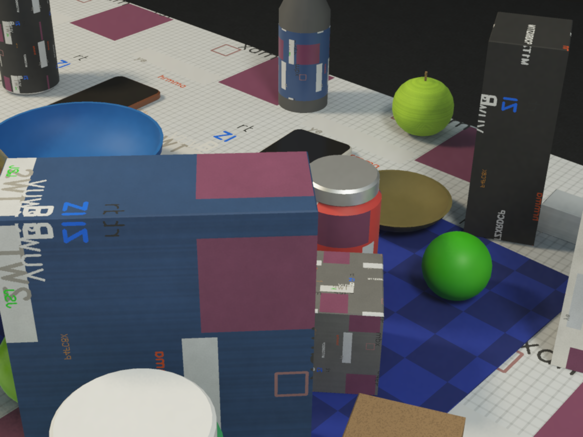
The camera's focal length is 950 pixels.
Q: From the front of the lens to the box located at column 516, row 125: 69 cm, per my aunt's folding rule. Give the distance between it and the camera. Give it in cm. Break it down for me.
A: Distance from the camera = 69.0 cm, as given
No estimate is needed, so the answer is 69.0 cm.
